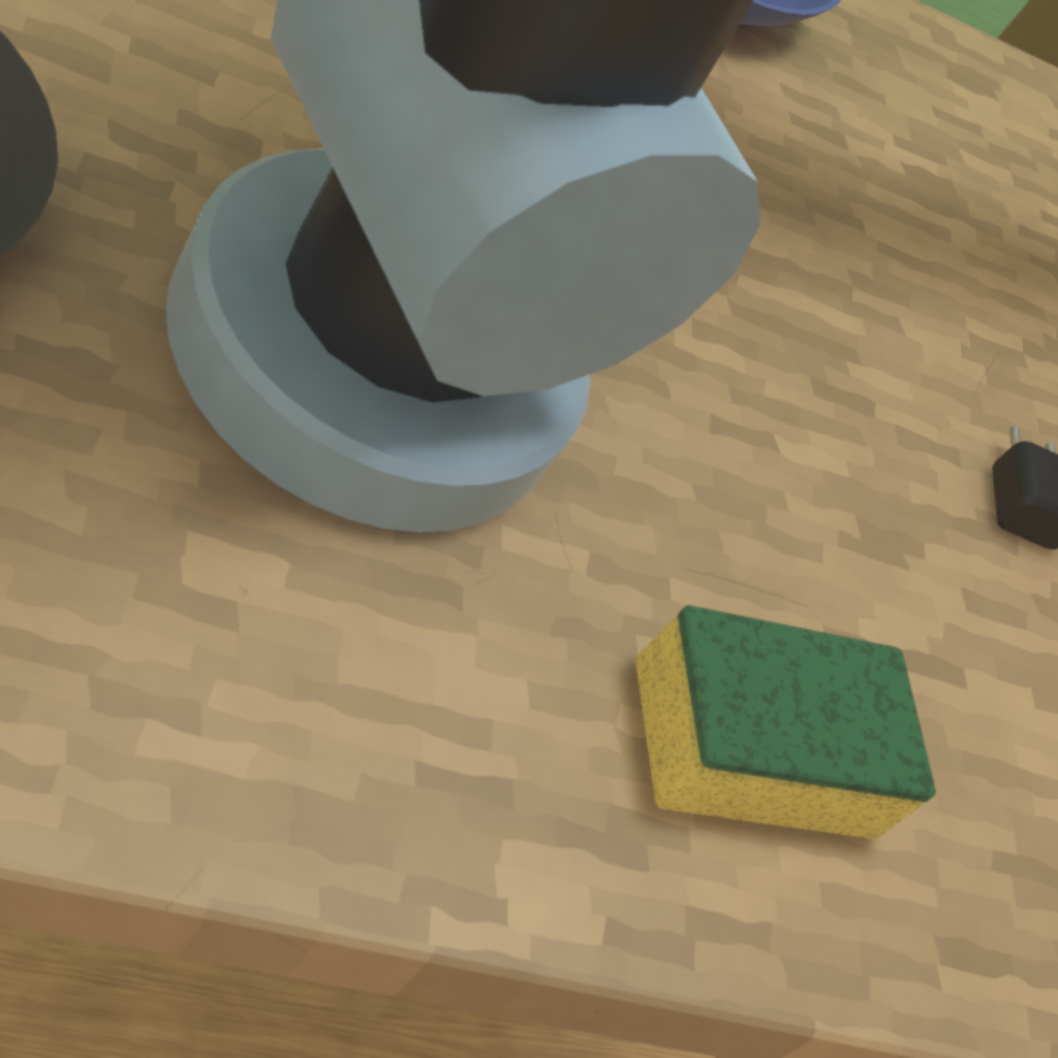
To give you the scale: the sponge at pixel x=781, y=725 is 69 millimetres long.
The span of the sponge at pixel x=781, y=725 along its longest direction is 69 millimetres.
